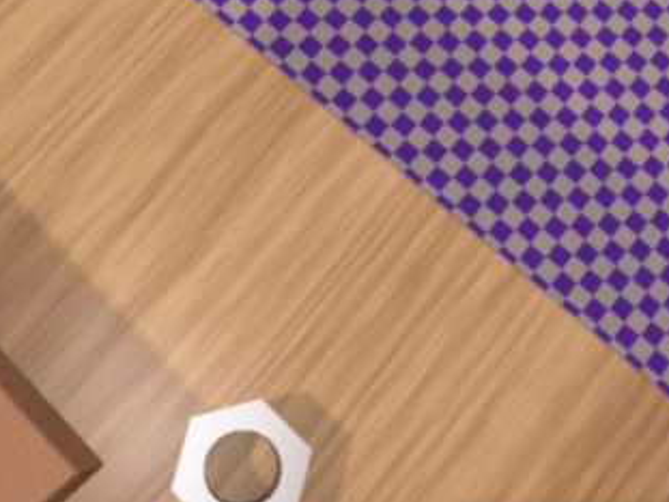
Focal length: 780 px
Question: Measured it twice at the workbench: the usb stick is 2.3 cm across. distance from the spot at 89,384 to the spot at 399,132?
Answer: Around 78.4 cm

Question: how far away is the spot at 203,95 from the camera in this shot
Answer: Around 28.1 cm

